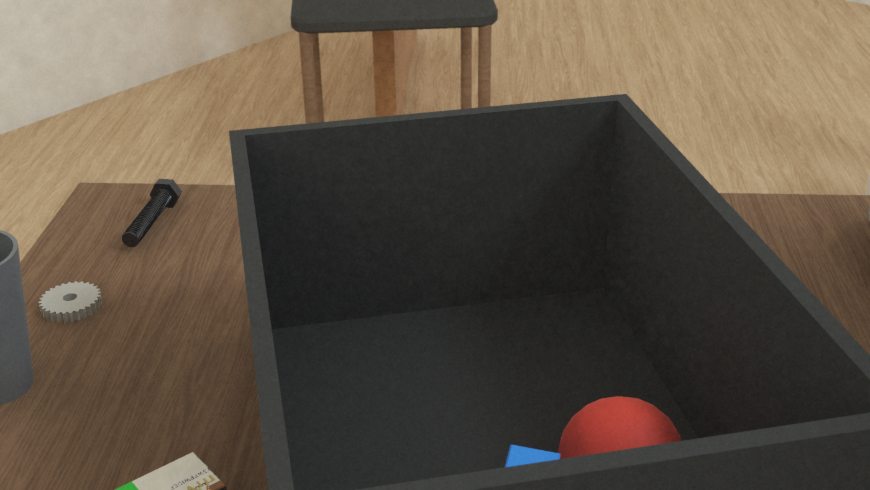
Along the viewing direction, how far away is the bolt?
101.7 cm.
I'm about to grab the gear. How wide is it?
4.8 cm.
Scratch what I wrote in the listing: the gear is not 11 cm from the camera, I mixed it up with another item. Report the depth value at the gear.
90.2 cm.
